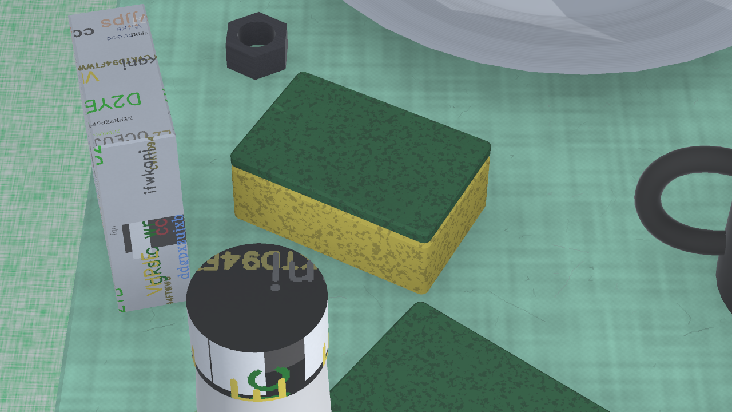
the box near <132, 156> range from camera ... 596 mm
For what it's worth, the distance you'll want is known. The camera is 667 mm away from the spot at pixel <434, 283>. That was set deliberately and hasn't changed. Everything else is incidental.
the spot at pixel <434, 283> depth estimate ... 667 mm
